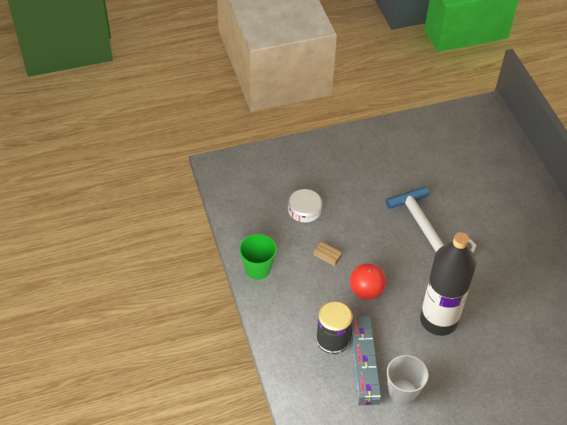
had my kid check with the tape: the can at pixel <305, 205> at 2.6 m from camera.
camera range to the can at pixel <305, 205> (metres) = 2.6
